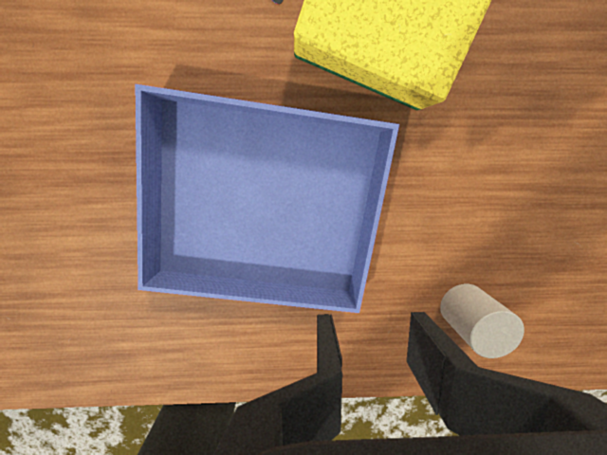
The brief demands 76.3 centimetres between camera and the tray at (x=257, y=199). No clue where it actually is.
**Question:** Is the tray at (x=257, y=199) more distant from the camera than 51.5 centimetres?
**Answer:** No

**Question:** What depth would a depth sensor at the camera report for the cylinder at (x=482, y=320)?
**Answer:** 19.4 centimetres

